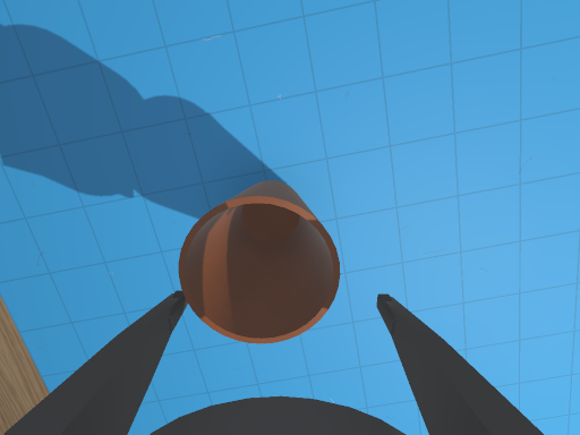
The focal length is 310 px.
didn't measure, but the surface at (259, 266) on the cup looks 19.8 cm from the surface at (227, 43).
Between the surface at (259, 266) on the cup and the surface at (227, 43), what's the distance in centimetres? The 3D distance between the surface at (259, 266) on the cup and the surface at (227, 43) comes to 15.1 cm.
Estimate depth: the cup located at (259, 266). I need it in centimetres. The camera is separated from the cup located at (259, 266) by 20.8 cm.
